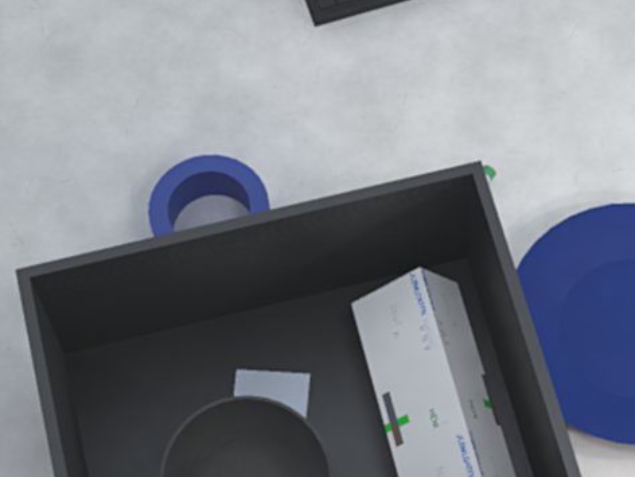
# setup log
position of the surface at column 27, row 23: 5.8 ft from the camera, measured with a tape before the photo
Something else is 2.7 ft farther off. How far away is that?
8.5 ft
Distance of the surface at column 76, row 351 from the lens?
Approx. 5.3 ft
